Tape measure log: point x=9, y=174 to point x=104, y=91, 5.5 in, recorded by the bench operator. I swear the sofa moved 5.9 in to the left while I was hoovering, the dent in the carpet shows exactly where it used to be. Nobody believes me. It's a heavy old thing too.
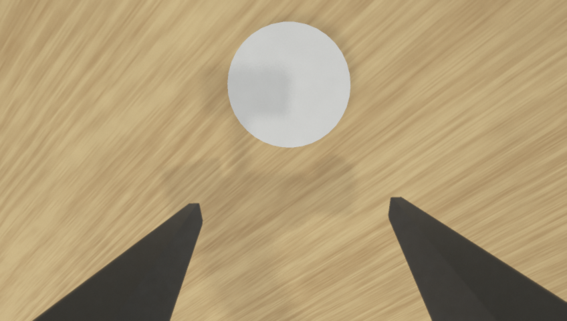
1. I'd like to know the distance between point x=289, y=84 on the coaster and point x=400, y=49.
3.3 in
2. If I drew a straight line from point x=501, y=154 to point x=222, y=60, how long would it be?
9.2 in
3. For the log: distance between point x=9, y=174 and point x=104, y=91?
5.5 in
